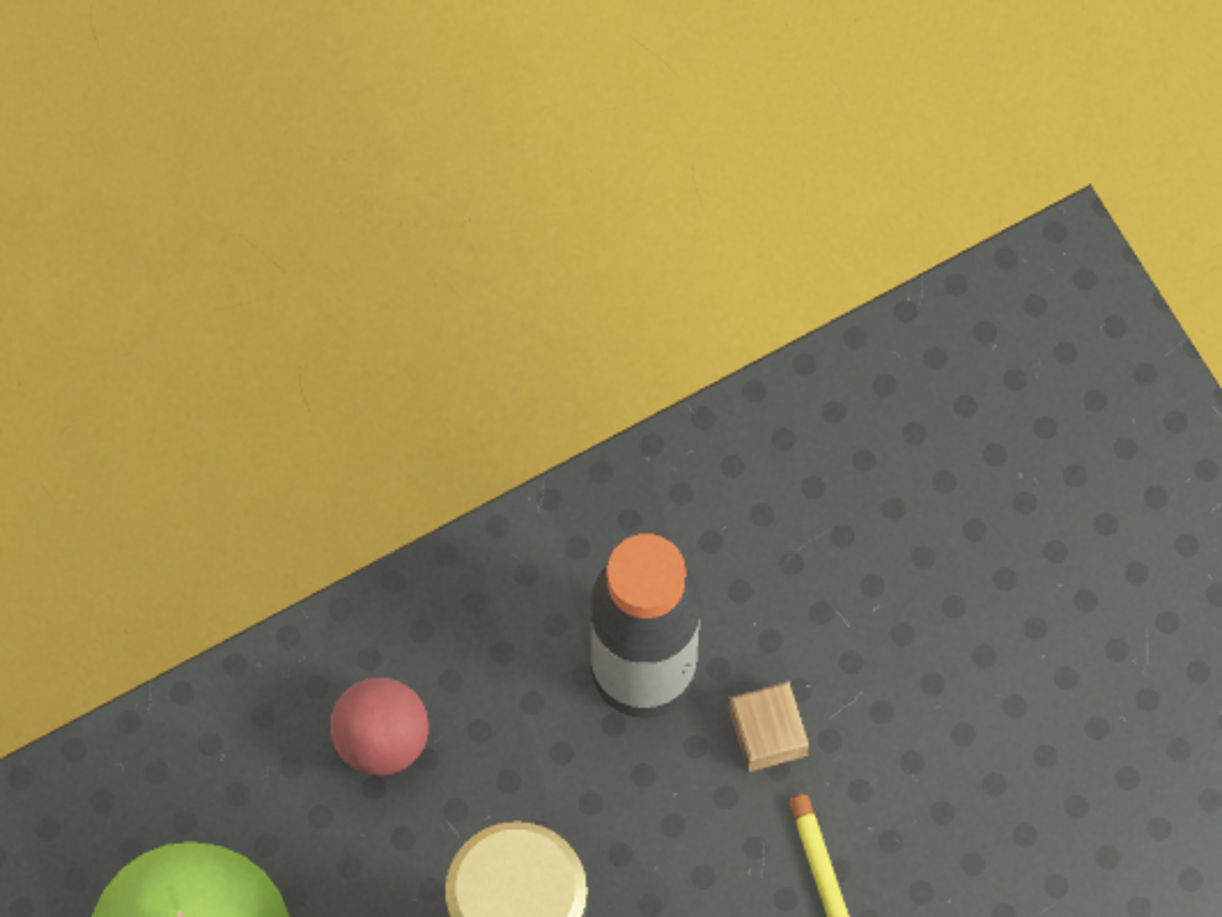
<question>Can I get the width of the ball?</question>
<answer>approximately 0.04 meters</answer>
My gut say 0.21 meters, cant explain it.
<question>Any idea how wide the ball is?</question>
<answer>approximately 0.04 meters</answer>
